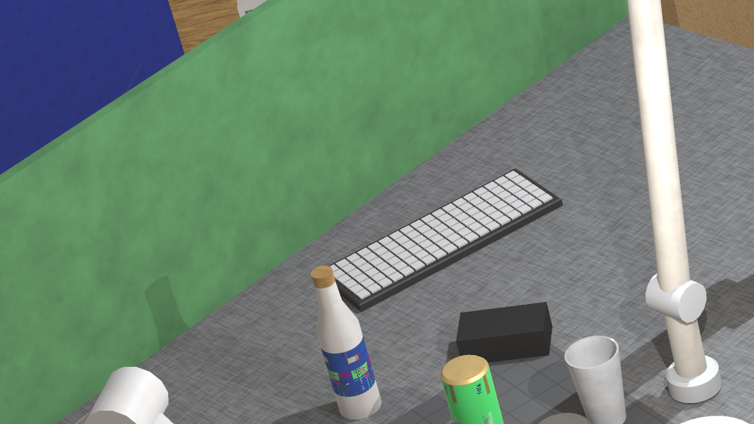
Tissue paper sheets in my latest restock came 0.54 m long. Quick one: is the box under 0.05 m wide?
No.
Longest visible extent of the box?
Approximately 0.14 m.
